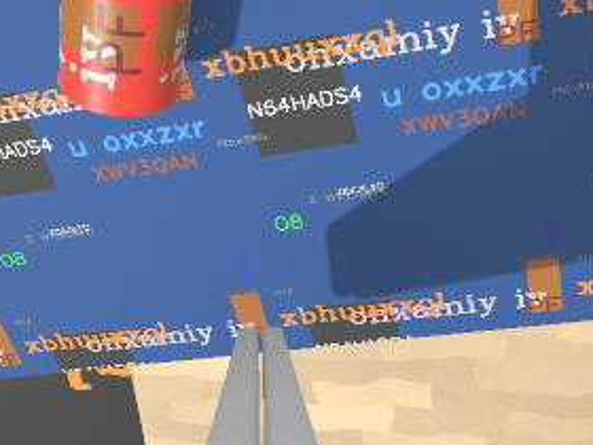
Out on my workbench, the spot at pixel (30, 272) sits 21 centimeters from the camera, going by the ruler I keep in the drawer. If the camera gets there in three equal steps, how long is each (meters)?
0.07 meters
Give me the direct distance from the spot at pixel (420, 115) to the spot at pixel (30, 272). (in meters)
0.109 meters
